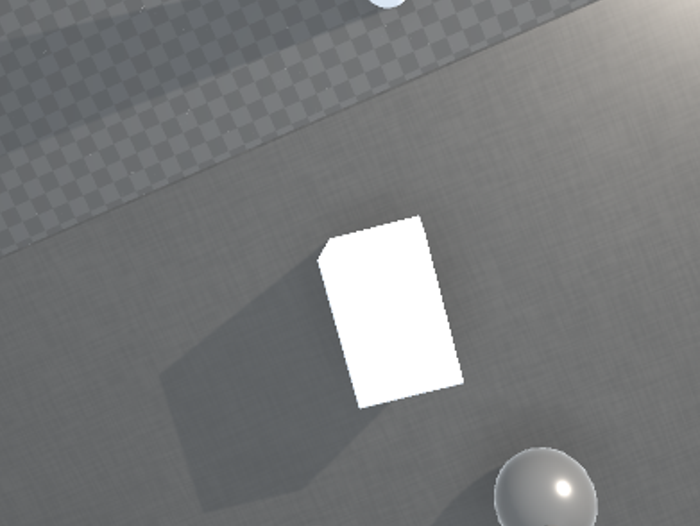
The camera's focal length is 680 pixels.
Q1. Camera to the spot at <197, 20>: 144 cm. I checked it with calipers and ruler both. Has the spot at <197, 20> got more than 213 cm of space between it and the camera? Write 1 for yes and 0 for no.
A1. 0

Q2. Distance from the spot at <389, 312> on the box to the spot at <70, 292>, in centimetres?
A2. 28

